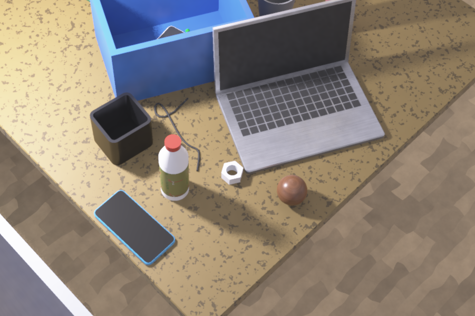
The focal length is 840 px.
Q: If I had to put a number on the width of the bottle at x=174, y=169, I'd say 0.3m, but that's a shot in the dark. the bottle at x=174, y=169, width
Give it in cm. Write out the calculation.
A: Depth: about 156.0 cm
Edge pixels: (159, 167), (188, 167)
Size in pixels = 188 - 159 = 29 px
Physical size = depth * size in pixels / focal length = 156.0 * 29 / 840 = 5.4 cm
